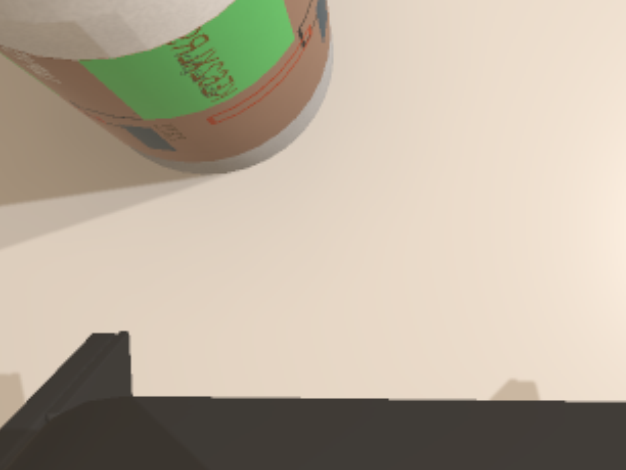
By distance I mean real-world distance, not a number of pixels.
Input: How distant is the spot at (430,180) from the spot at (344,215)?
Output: 0.022 m
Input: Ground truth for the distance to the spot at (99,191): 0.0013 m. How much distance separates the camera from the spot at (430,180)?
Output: 0.197 m
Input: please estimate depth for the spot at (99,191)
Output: It looks closer to 0.203 m, so I'd double-check that 0.0013 m.
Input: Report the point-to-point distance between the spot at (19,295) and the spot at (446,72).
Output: 0.113 m
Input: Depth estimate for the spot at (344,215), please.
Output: 0.198 m
